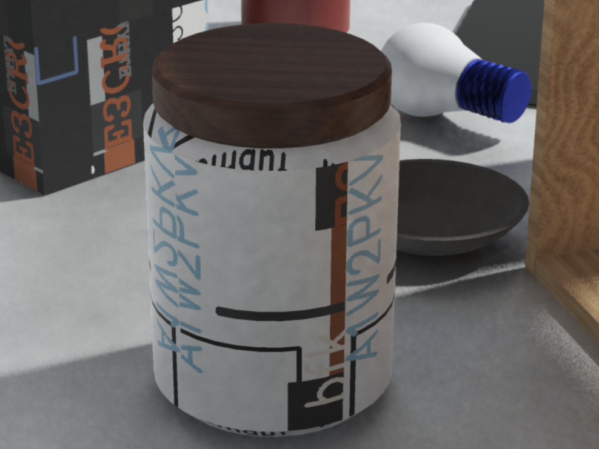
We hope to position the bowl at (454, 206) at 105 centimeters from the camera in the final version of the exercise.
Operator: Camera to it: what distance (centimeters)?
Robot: 69.1
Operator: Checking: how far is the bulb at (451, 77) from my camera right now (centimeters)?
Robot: 76
